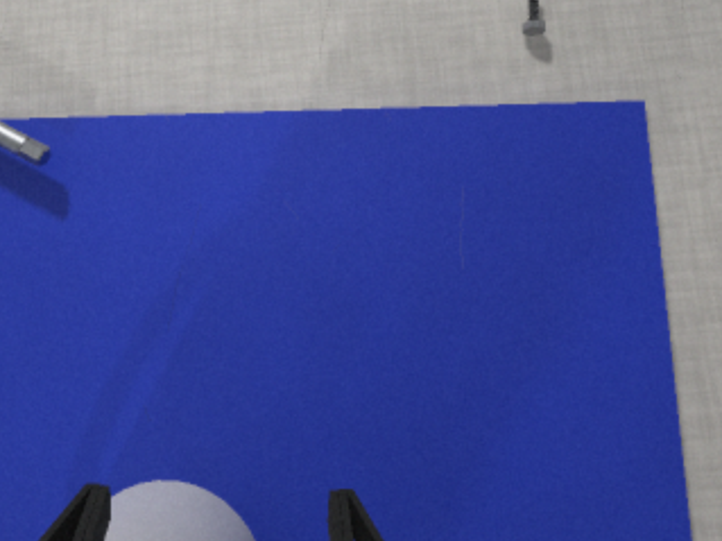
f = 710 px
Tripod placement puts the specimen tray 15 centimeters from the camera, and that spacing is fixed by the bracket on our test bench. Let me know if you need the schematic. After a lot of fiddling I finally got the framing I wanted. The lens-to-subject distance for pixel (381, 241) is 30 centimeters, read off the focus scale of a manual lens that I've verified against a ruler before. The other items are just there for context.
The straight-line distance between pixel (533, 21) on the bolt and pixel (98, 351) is 23 centimeters.
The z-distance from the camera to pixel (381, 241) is 30 centimeters.
